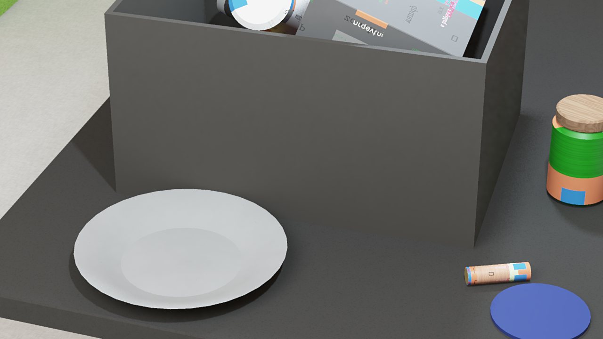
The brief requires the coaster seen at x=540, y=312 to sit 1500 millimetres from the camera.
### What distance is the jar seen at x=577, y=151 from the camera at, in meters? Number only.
1.73

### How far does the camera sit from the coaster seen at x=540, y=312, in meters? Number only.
1.6

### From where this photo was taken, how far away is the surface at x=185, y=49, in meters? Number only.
1.67

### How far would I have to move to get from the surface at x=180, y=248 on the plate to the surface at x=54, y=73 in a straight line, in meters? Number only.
1.77

